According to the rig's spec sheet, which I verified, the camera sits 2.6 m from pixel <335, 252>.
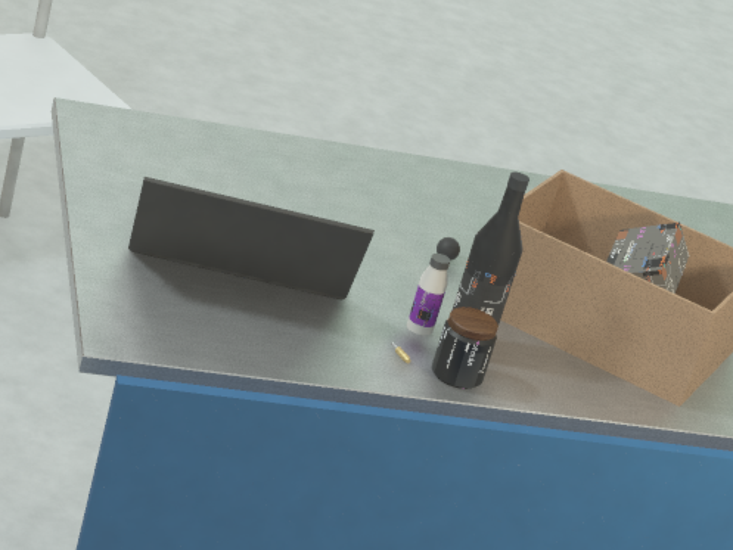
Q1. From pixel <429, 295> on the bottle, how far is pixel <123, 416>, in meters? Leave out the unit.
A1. 0.59

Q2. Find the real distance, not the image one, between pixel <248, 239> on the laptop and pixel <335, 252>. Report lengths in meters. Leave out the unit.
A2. 0.1

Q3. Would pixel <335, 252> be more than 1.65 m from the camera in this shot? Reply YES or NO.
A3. YES.

